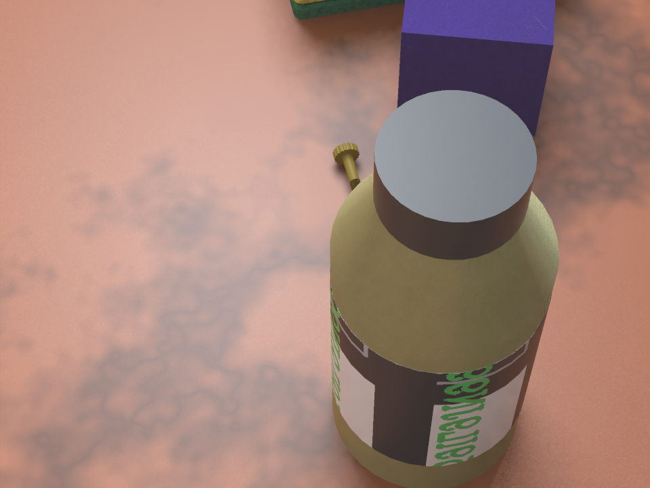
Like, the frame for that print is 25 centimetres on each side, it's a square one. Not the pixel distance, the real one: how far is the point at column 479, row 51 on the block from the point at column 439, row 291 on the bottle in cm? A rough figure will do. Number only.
12
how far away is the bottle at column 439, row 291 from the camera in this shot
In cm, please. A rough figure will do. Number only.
26
